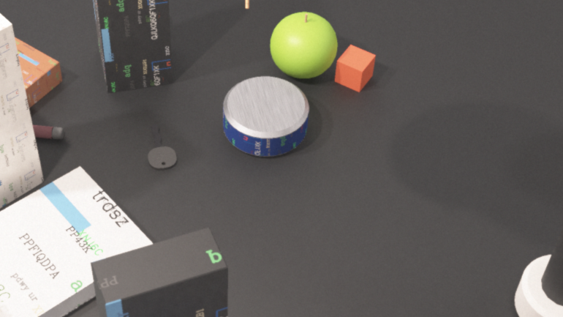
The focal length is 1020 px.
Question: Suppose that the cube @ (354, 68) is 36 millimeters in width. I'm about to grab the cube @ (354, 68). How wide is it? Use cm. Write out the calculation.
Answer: Physical size = 3.6 cm, as given
There's nothing to calculate: the width is 3.6 cm.
